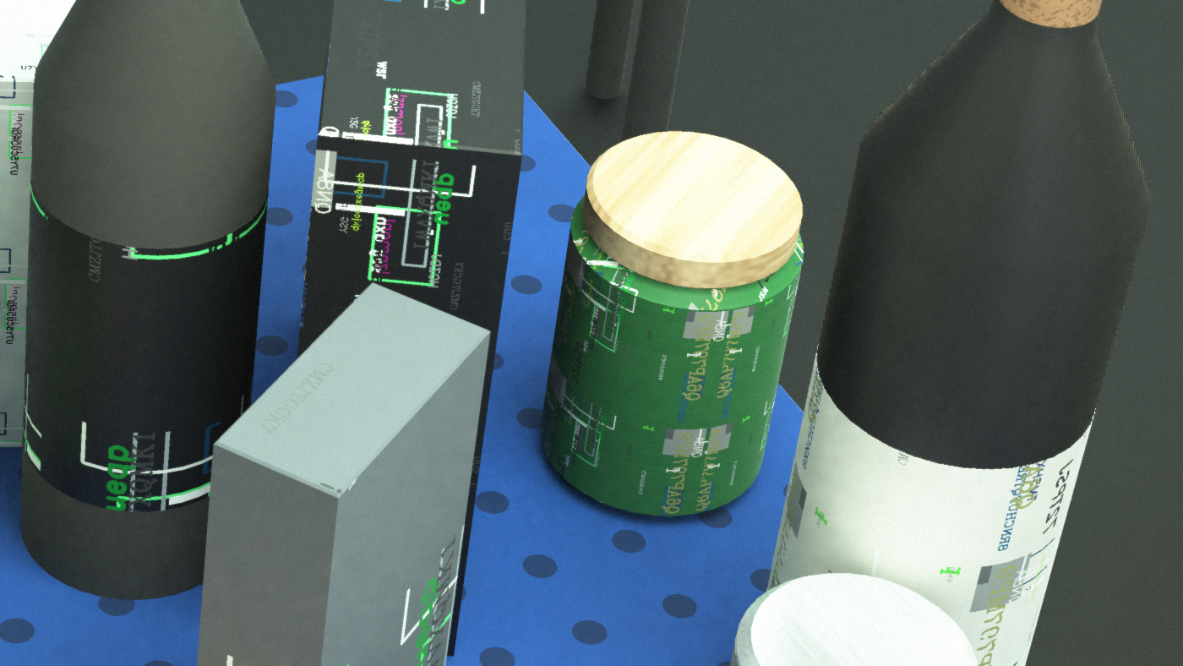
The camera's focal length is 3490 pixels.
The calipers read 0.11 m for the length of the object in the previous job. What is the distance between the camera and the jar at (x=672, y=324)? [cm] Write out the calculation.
True size ≈ 13.7 cm
Opposite edges: (645, 514), (703, 133)
Size in the image = √((703 − 645)² + (514 − 133)²) = 385 px
Depth = focal length × true size / size in the image = 3490 × 13.7 / 385 = 124.2 cm
